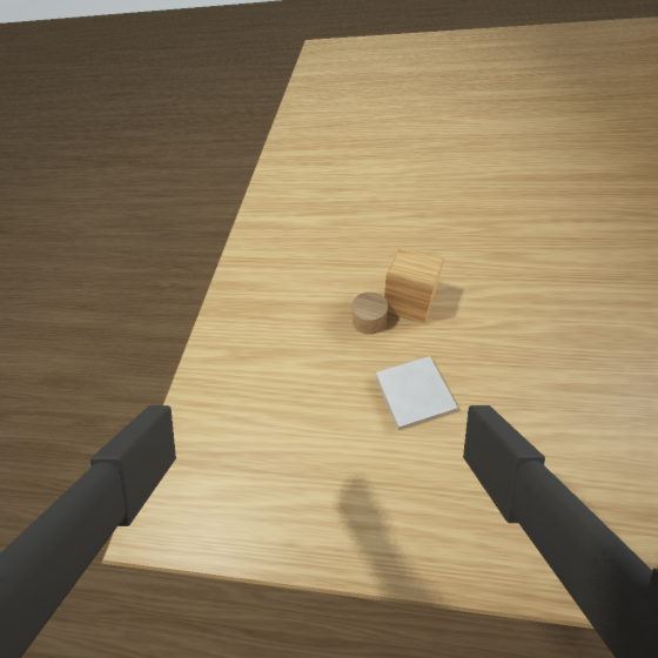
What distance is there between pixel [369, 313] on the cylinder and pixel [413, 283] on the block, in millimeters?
44 millimetres.

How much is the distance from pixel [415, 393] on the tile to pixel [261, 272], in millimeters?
199 millimetres.

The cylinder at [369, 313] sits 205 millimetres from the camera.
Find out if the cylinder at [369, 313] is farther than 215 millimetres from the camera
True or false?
False.

